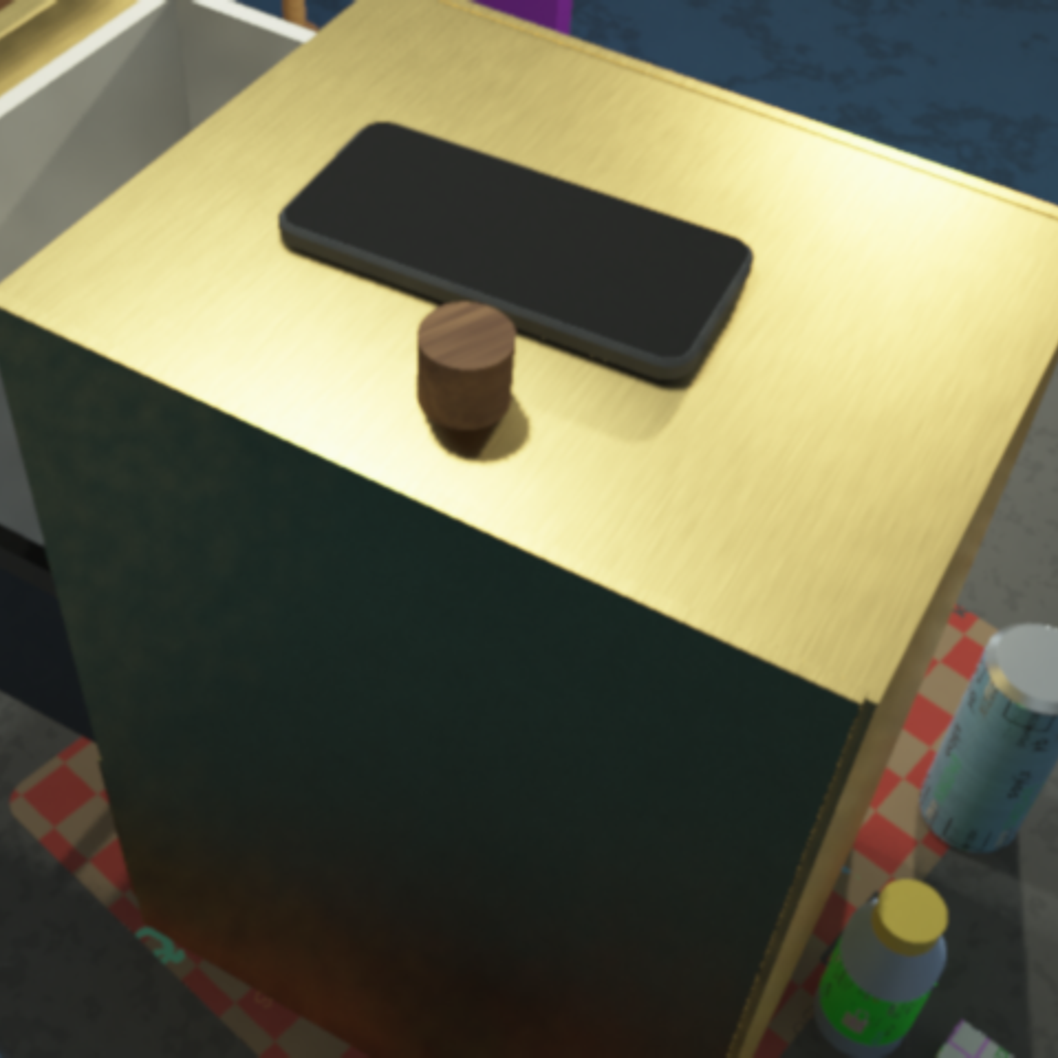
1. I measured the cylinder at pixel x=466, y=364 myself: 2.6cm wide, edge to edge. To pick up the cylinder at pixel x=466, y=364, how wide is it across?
2.6cm
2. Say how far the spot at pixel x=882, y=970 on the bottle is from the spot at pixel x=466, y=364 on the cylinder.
39.1cm
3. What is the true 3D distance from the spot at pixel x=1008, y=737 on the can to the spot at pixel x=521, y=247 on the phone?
38.9cm
